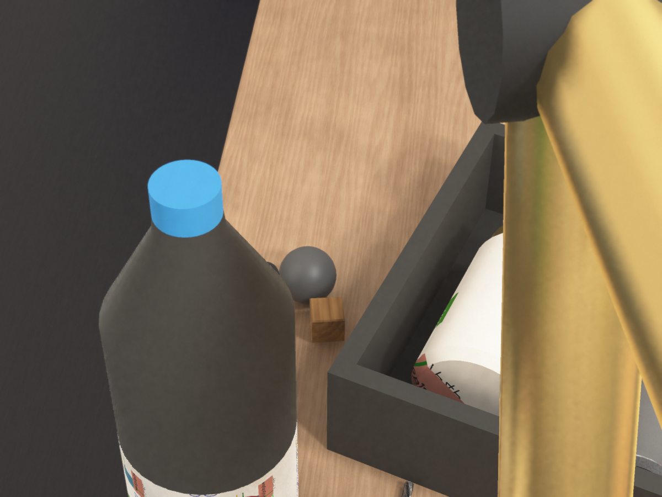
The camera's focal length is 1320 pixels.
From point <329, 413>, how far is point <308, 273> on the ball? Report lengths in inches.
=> 5 in.
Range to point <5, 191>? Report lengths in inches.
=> 87 in.
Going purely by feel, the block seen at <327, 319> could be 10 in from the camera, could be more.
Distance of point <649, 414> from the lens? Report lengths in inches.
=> 31 in.
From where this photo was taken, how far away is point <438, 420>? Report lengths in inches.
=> 30 in.
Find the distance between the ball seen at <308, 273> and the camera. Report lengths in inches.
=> 35 in.
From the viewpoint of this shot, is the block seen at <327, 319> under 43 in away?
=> Yep.
